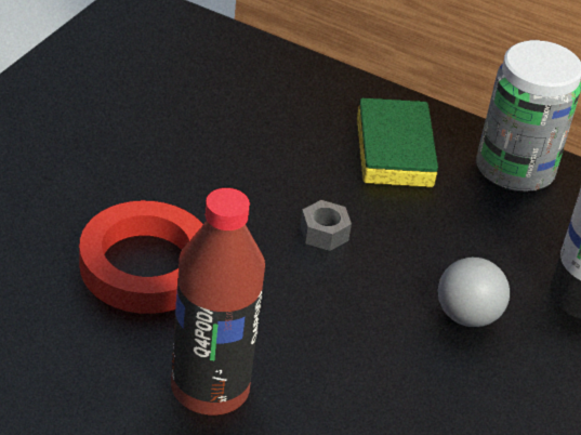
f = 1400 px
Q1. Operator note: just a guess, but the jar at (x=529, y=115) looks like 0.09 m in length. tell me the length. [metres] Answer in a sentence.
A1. The true length of the jar at (x=529, y=115), not its pixel size, is 0.14 m.

